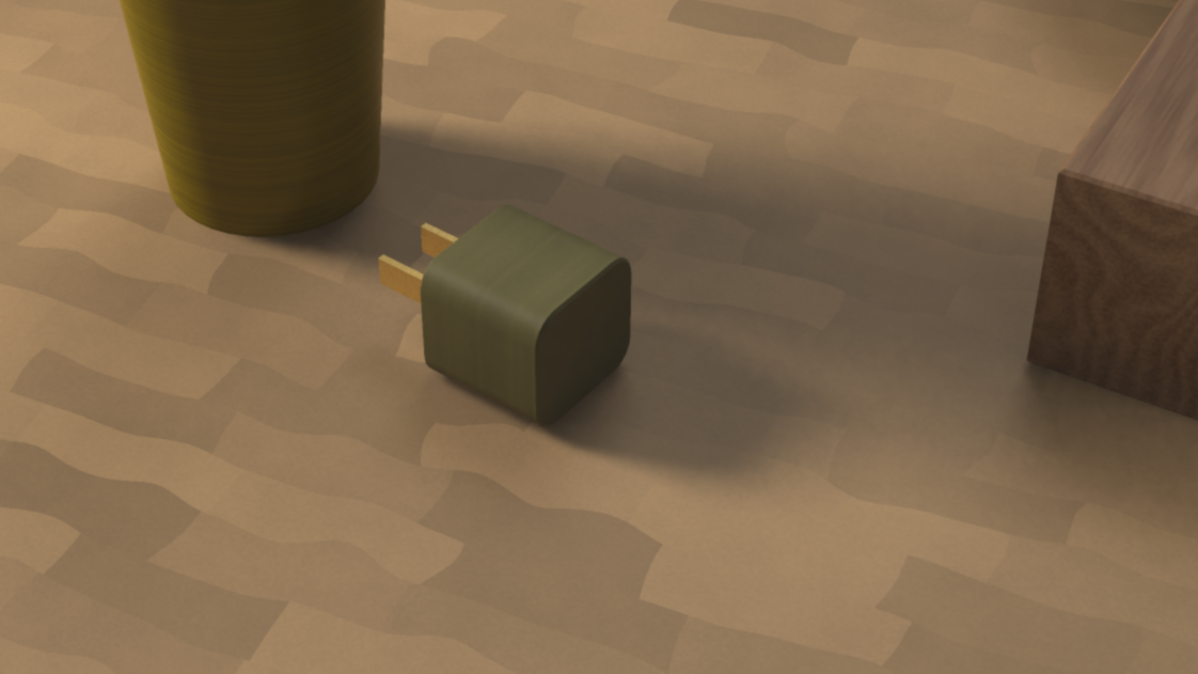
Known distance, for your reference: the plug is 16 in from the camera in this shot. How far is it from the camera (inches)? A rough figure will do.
It's 16 in, as stated.
